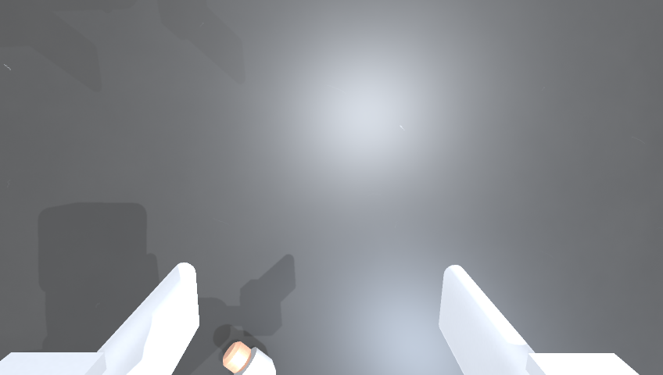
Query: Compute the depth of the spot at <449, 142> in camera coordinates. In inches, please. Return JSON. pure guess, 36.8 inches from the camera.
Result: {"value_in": 10.3}
